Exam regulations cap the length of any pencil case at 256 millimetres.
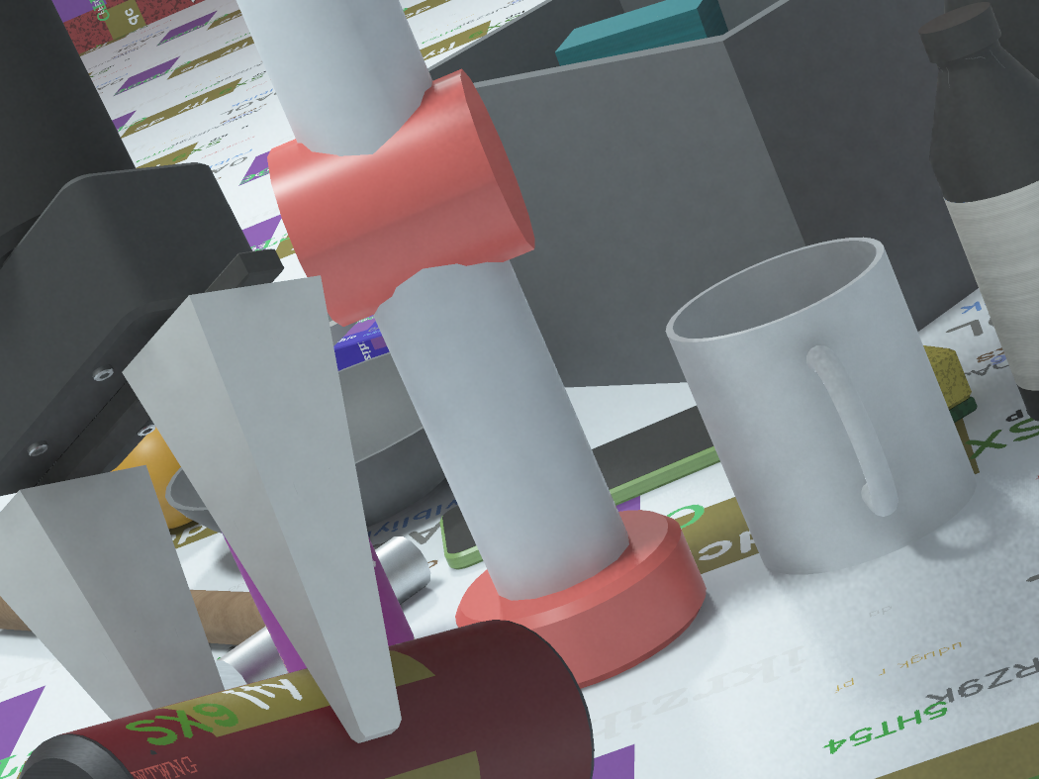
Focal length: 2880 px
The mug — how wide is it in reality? 90 millimetres
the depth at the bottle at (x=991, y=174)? 1143 millimetres
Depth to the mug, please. 1108 millimetres
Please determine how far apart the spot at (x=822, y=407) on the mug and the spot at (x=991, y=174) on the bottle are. 122 millimetres
